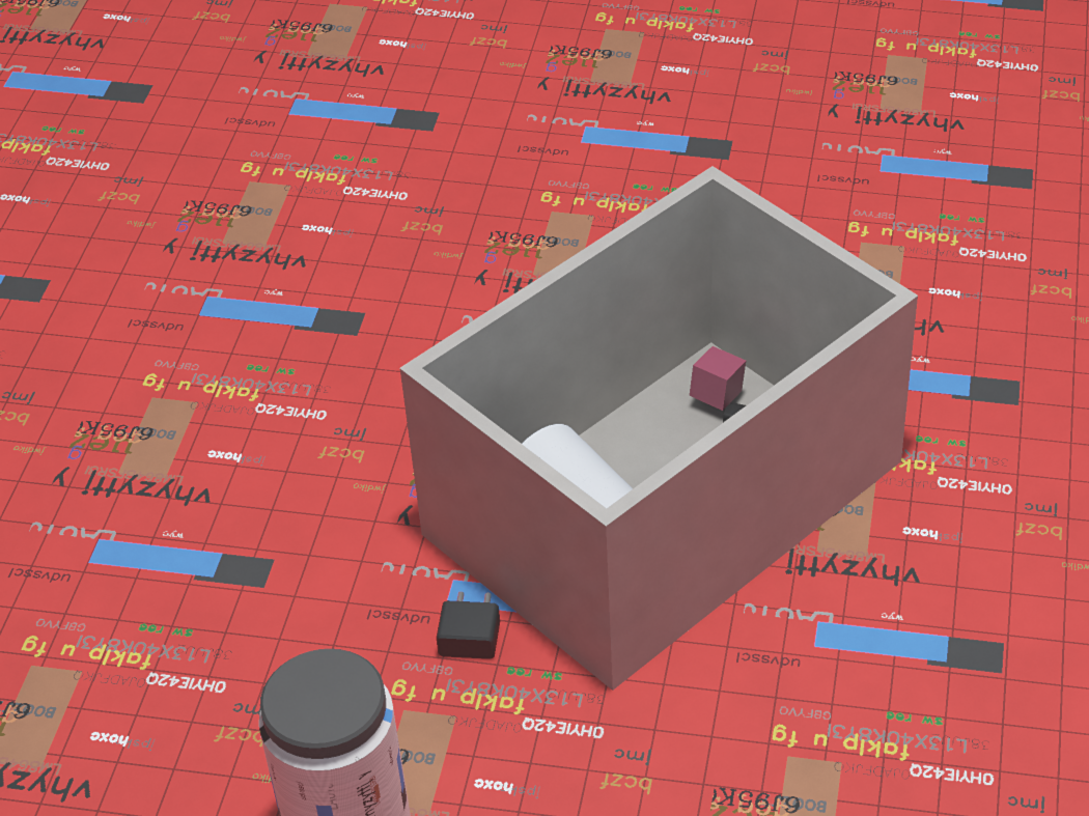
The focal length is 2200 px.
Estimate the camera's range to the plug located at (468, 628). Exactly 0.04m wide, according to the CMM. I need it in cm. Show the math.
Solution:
Real span ≈ 4.0 cm (given)
Edges: (439, 623), (498, 627)
Span in pixels = √((498 − 439)² + (627 − 623)²) = 59 px
Distance from the camera = focal length × real span / span in pixels = 2200 × 4.0 / 59 = 149.2 cm
